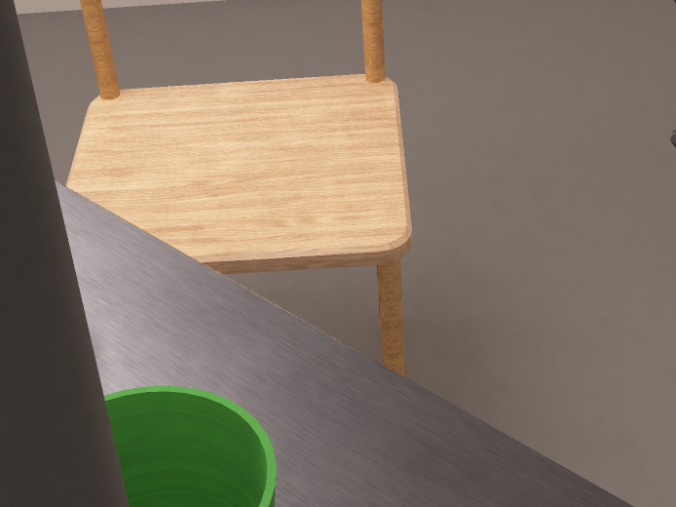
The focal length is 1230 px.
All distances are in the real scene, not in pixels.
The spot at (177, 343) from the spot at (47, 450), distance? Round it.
0.48 m
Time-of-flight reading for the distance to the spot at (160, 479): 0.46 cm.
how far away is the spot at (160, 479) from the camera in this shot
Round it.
It looks closer to 0.46 m, so I'd double-check that 0.46 cm.
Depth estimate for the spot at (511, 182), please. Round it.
2.34 m
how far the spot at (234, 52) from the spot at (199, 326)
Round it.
2.26 m
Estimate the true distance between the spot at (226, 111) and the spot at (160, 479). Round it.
1.29 m
